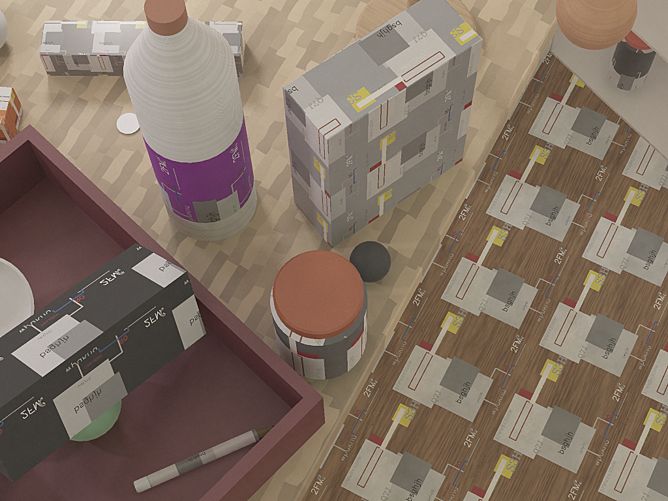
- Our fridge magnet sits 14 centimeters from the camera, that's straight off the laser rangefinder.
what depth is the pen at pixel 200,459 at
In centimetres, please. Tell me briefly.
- In camera coordinates, the pen at pixel 200,459 has a depth of 102.4 centimeters.
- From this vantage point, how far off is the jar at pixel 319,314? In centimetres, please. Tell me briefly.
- The distance from the camera to the jar at pixel 319,314 is 96.9 centimeters.
